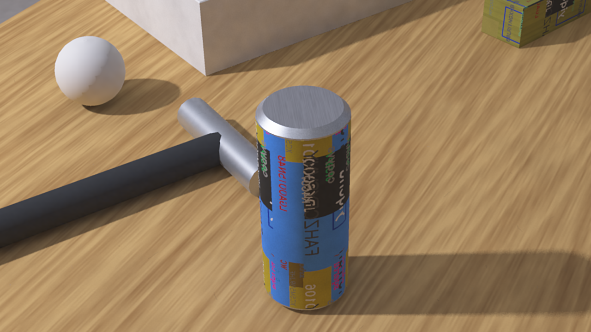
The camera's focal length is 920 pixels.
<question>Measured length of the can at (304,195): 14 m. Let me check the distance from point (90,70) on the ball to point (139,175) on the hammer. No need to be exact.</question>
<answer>13 centimetres</answer>
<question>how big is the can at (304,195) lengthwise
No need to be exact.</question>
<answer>I think there's been a mix-up: it looks like 14 centimetres, not 14 m.</answer>
